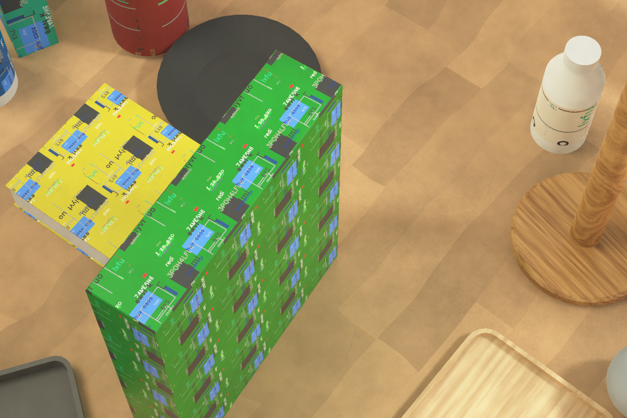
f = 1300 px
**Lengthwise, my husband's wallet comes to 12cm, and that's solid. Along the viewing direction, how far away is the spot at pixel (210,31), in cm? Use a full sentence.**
The distance between the lens and the spot at pixel (210,31) is 123cm.

